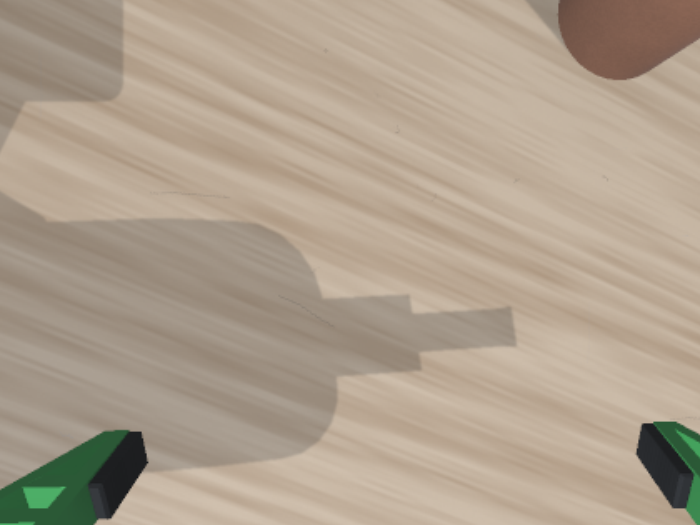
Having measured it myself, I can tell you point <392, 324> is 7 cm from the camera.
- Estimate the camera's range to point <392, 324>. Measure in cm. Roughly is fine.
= 7
